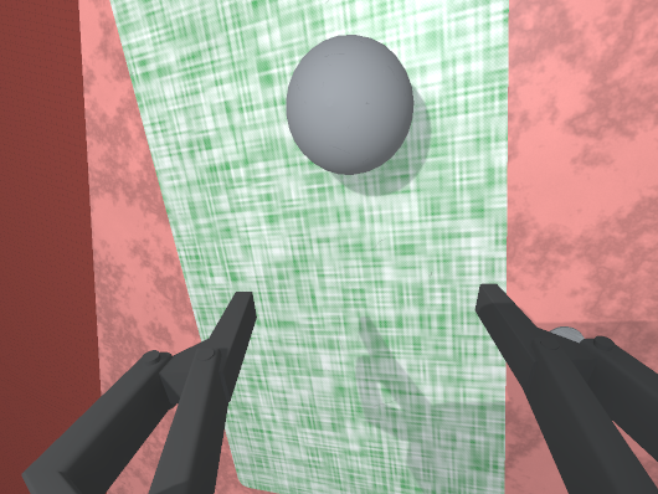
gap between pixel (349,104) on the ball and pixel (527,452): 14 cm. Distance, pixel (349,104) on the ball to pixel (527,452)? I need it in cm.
I'll go with the given 14 cm.

